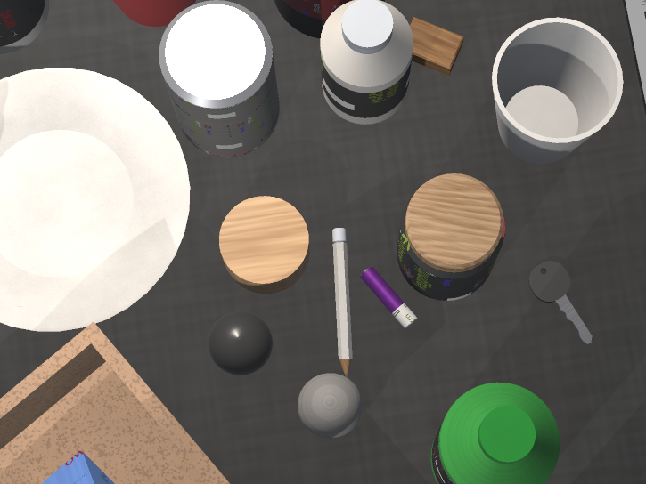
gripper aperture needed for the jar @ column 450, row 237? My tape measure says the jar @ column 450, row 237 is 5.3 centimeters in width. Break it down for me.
Actual size ≈ 5.3 cm, as given
So the width is 5.3 cm.
